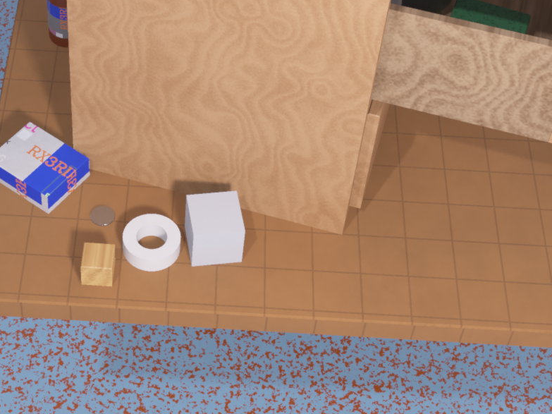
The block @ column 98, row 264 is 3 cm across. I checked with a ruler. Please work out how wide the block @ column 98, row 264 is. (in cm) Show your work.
Actual size = 3.0 cm (given)
So the width is 3.0 cm.
